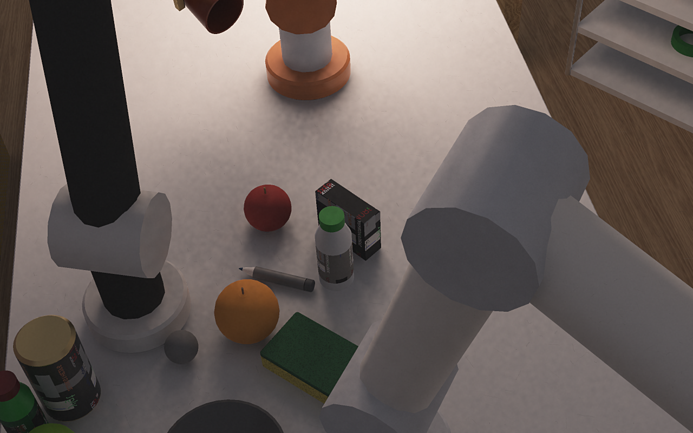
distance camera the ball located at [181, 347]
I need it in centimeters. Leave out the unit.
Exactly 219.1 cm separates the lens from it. 219.1
